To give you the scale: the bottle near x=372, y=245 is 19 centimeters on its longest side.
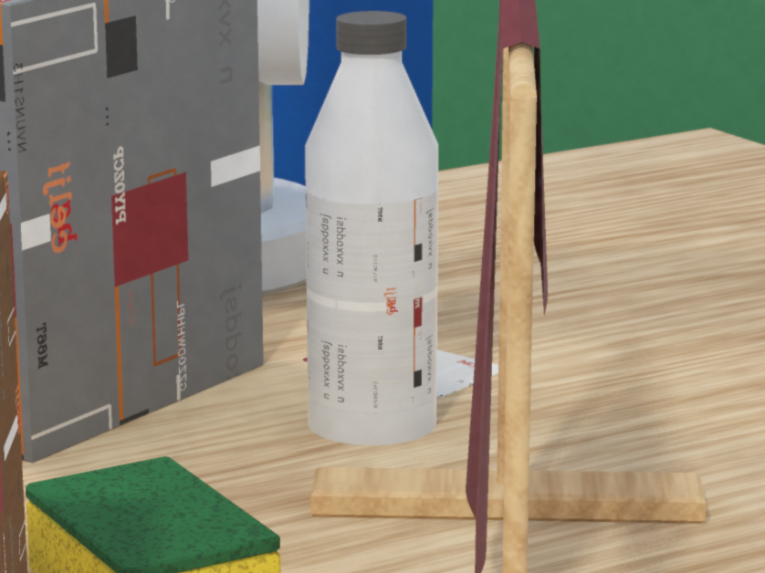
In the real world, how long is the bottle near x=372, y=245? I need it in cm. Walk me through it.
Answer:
Actual span ~ 19.0 cm (as stated)
No estimate is needed, so the answer is 19.0 cm.
